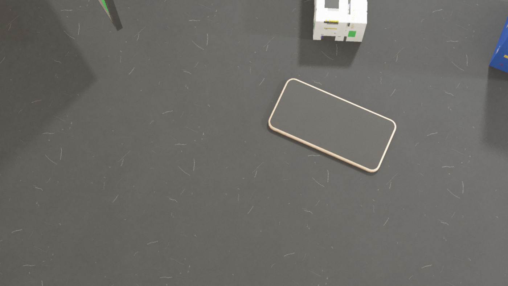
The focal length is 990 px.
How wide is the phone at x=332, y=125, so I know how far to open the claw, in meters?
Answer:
0.08 meters
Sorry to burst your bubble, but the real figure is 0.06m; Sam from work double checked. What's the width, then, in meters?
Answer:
0.06 meters
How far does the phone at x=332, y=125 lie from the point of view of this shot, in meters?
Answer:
1.02 meters
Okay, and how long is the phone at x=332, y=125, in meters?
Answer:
0.12 meters
